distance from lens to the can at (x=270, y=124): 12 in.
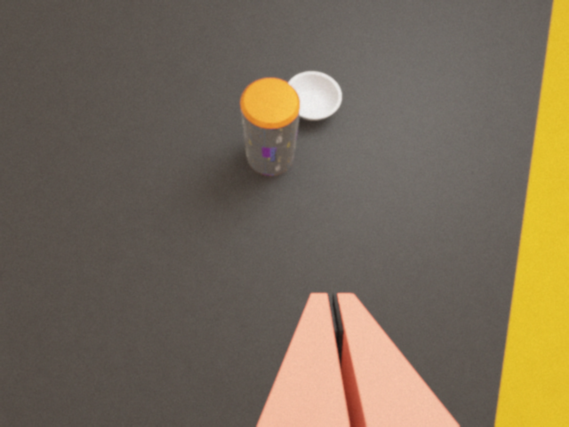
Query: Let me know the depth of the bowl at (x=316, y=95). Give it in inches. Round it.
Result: 17 in.
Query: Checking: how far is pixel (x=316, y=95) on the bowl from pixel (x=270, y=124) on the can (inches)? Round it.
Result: 6 in.
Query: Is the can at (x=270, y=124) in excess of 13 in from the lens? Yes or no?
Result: No.
